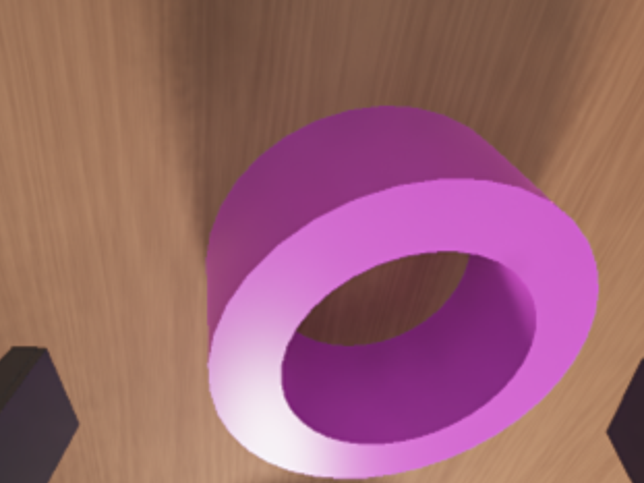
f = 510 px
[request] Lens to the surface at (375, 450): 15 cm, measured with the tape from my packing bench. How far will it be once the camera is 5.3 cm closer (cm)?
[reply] 9.7
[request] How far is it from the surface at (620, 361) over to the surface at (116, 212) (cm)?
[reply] 21.8
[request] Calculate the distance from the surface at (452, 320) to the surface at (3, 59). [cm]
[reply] 14.4
